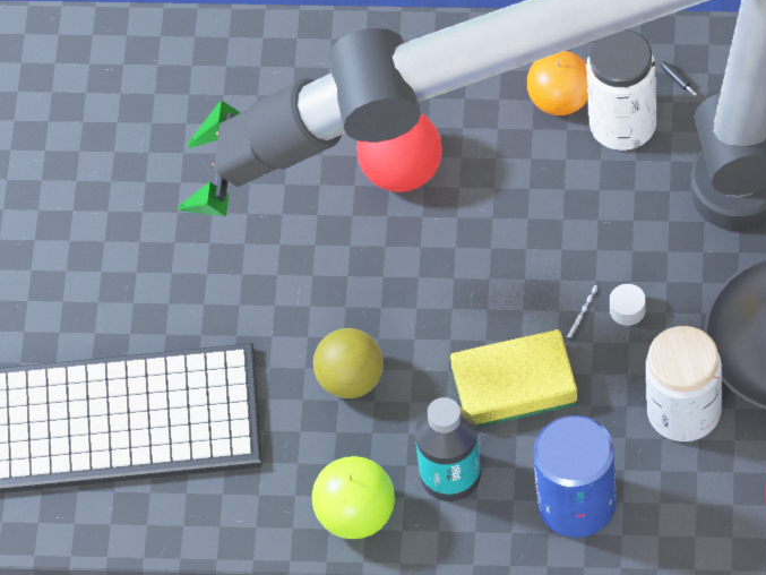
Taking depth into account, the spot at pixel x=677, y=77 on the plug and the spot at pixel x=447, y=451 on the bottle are 0.5 m apart.
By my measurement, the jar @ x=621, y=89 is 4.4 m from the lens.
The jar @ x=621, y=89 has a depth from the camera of 4.4 m.
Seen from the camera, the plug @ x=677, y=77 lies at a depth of 4.5 m.
